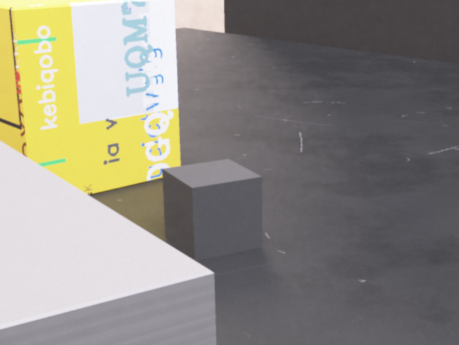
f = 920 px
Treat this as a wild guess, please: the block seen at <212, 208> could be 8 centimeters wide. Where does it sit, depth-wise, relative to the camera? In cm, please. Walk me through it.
Physical size ≈ 3.2 cm
Edges: (164, 212), (262, 207)
Apparent size = √((262 - 164)² + (212 - 207)²) = 98 px
Distance from the camera = focal length × physical size / apparent size = 920 × 3.2 / 98 = 30.0 cm
